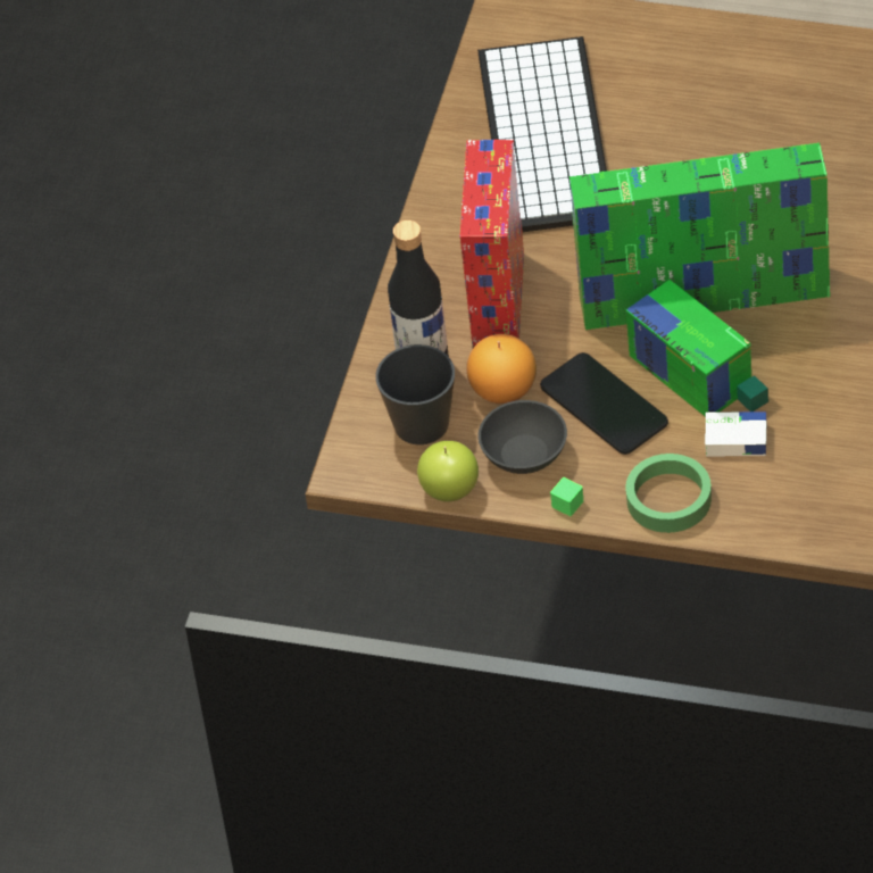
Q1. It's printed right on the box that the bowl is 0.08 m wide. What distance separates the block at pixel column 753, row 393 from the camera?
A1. 4.24 m.

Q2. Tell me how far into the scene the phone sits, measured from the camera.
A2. 4.26 m.

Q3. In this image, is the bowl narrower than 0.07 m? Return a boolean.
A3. False

